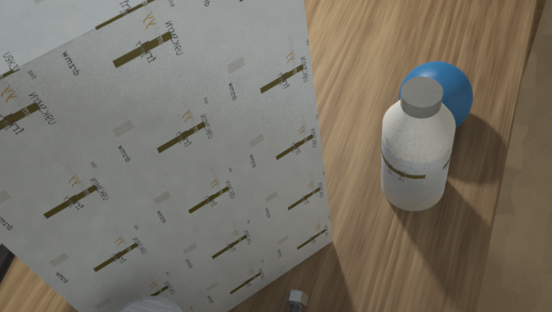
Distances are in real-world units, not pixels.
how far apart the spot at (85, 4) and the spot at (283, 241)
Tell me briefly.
Close to 0.261 m.

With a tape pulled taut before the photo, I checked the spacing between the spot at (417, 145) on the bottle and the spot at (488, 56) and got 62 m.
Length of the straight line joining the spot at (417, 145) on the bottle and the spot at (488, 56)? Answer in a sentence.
Roughly 0.222 m. The 62 m figure must have the wrong number or unit.

